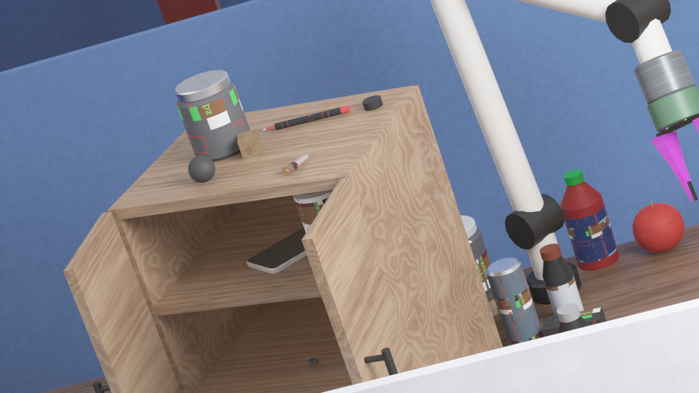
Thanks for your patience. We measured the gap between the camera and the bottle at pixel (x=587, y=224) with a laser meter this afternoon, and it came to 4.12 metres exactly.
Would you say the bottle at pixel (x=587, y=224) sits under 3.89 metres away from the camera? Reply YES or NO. NO
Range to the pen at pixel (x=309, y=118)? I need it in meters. 3.67
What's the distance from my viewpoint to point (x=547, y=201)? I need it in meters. 4.05
